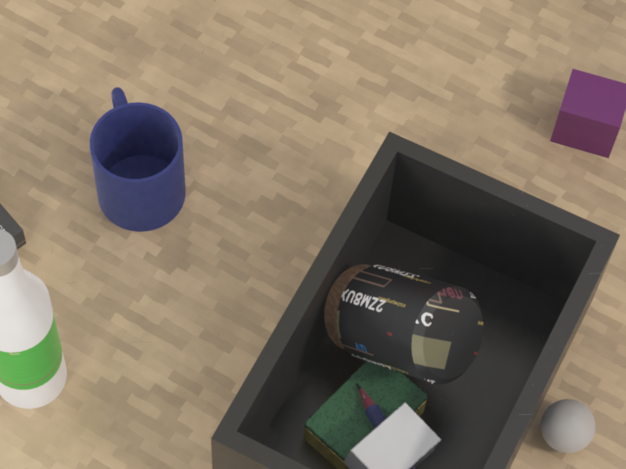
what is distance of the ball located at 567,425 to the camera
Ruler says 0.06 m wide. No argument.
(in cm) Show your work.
Physical size ≈ 6.0 cm (as stated)
Edges: (541, 426), (595, 426)
Apparent size = 595 - 541 = 54 px
Focal length ≈ 1690 px
Depth = focal length * physical size / apparent size = 1690 * 6.0 / 54 = 187.8 cm
